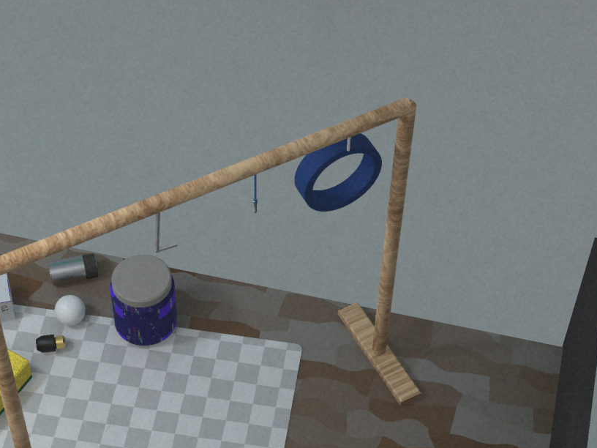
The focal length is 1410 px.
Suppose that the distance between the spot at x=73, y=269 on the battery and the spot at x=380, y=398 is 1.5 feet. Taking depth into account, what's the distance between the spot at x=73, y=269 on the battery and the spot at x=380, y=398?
1.5 feet

